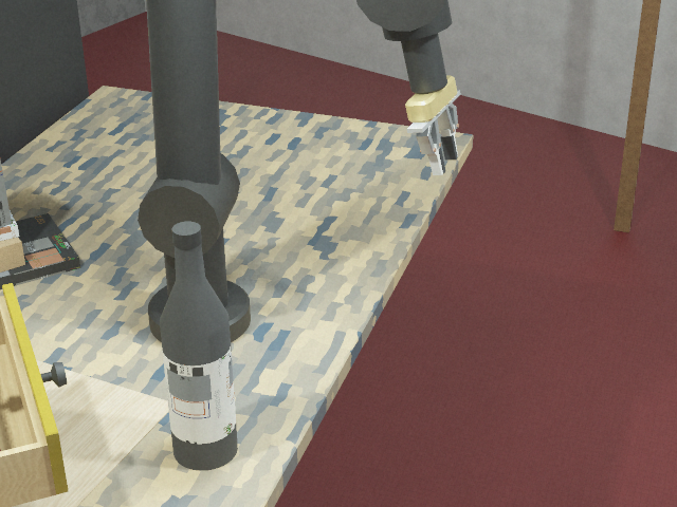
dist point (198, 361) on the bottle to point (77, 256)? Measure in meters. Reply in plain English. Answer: 0.525 m
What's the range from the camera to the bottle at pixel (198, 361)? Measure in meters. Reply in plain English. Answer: Close to 1.288 m.
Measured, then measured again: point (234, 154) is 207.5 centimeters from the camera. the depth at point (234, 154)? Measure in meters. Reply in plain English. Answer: From what you told me, 2.075 m.
